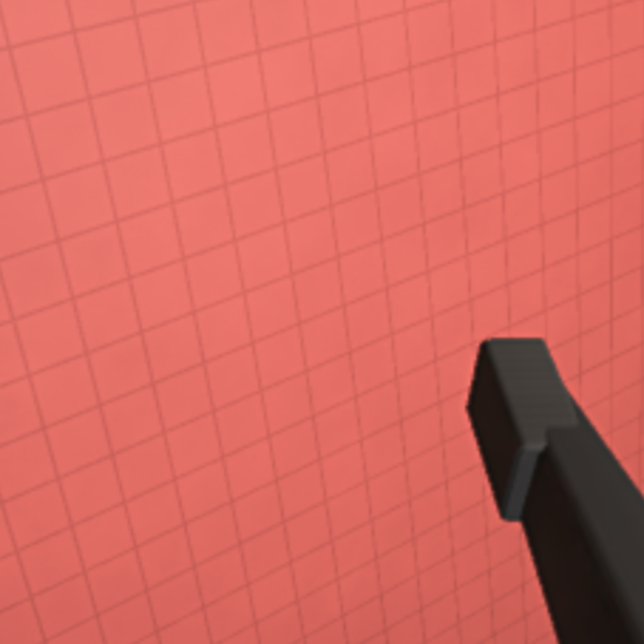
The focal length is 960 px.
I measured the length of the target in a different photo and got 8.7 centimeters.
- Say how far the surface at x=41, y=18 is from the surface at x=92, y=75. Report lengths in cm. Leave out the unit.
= 3.2
